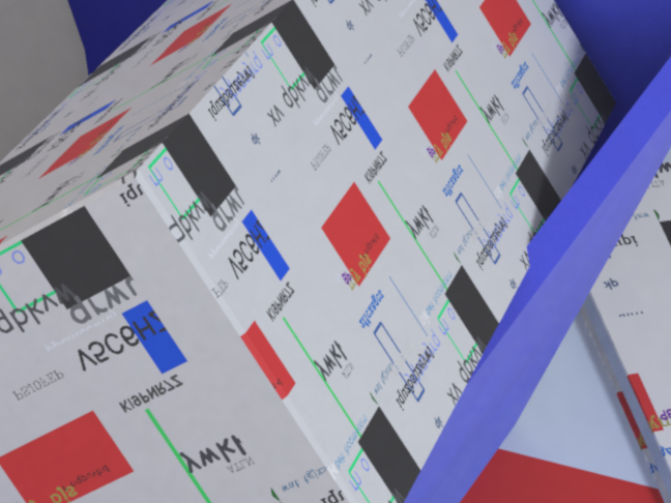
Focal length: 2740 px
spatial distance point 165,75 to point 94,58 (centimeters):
20.6
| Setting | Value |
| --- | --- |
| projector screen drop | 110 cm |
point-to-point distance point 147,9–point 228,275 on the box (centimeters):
26
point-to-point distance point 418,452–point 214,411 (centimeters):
4.2
